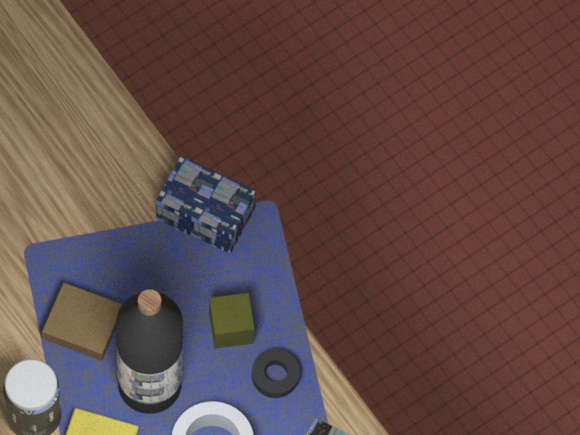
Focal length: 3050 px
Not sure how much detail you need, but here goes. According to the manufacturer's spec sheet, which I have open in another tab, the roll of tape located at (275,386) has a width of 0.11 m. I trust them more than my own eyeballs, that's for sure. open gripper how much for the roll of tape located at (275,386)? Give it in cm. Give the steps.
Real size = 11.0 cm (your figure)
There's nothing to calculate: the width is 11.0 cm.
